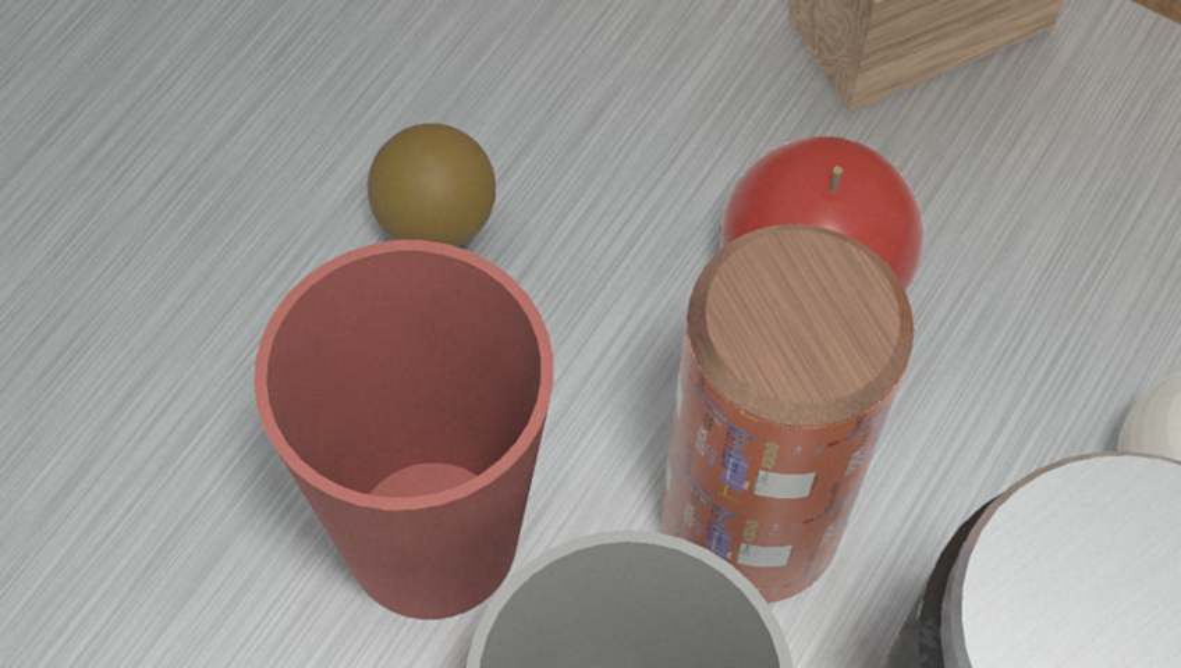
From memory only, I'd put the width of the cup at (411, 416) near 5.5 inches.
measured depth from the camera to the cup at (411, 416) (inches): 21.1
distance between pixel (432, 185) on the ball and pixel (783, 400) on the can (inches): 6.9
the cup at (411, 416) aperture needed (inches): 2.7
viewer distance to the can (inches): 16.9
